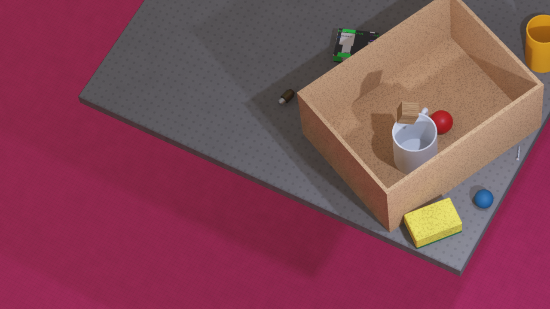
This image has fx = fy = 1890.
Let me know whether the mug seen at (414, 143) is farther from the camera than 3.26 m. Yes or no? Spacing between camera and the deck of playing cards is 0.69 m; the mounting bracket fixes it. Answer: Yes.
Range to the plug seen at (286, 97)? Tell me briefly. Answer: About 4.02 m.
